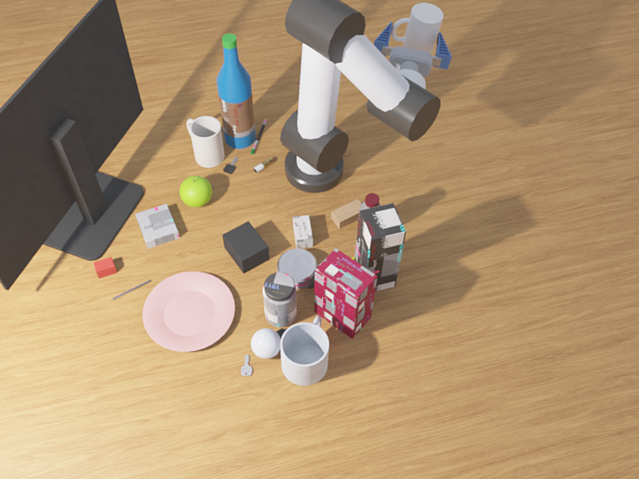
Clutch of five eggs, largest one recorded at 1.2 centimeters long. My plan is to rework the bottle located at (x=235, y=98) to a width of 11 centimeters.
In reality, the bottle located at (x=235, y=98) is 7 centimeters wide.
